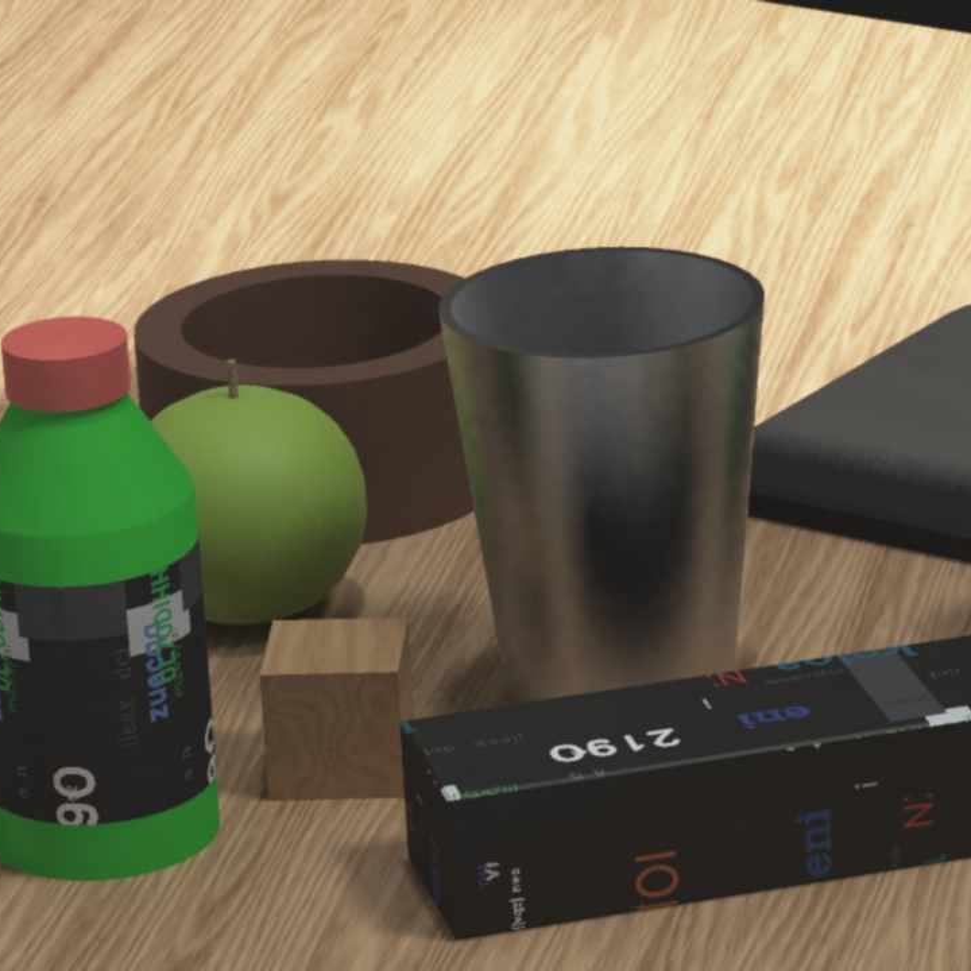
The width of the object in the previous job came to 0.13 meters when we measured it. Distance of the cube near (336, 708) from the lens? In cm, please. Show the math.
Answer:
True span ≈ 3.7 cm
Edge pixels: (261, 711), (412, 707)
Span in the image = sqrt((412 - 261)^2 + (711 - 707)^2) = 151 px
Focal length ≈ 5730 px
Distance from the camera = focal length * true span / span in the image = 5730 * 3.7 / 151 = 140.4 cm
